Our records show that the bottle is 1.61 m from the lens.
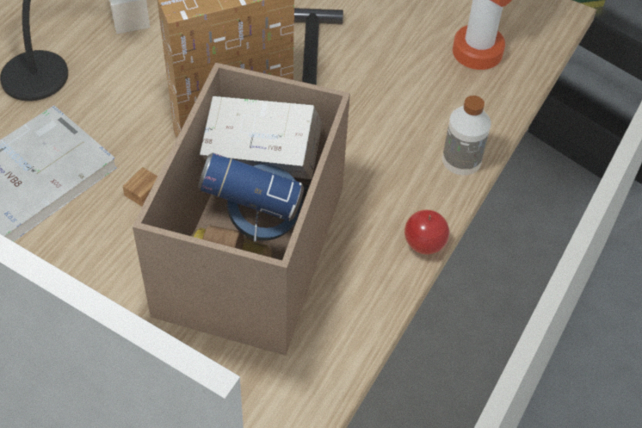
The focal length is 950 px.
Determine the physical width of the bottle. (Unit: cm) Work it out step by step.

Depth ~ 161.0 cm, as given
Edges: (448, 130), (486, 139)
Span in pixels = sqrt((486 - 448)**2 + (139 - 130)**2) = 39 px
Physical span = depth * span in pixels / focal length = 161.0 * 39 / 950 = 6.6 cm
